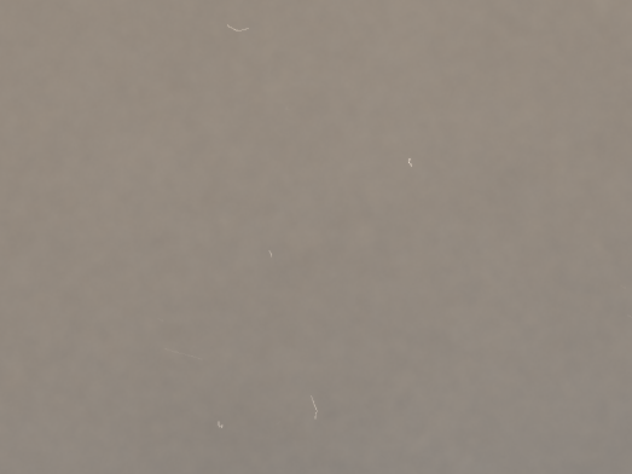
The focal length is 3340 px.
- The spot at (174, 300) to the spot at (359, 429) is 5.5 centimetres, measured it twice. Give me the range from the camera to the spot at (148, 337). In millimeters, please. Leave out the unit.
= 799
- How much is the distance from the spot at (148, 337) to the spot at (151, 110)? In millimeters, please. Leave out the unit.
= 54
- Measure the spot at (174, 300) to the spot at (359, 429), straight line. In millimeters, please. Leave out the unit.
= 55
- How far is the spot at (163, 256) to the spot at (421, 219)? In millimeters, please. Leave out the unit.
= 63
